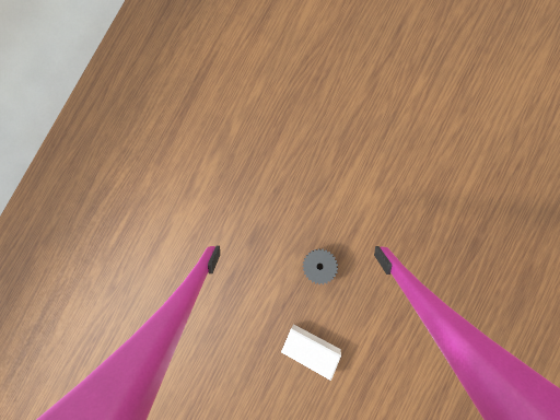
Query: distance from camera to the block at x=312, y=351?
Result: 22.6 centimetres.
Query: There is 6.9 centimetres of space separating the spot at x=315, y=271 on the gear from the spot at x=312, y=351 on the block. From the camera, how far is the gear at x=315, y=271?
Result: 23.6 centimetres.
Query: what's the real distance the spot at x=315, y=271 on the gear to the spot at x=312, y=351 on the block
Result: 6.9 centimetres.
